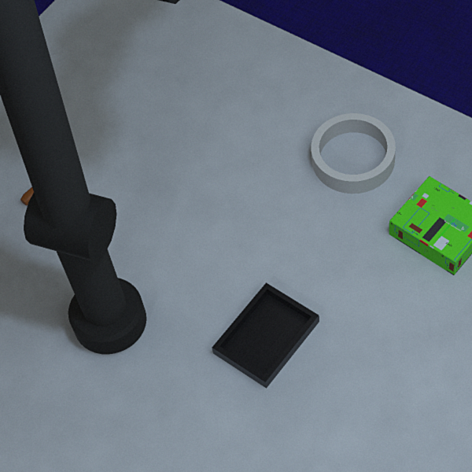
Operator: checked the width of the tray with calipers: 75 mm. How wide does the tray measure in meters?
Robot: 0.075
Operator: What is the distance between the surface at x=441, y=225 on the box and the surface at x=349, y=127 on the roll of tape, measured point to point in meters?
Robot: 0.141
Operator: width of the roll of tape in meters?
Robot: 0.074
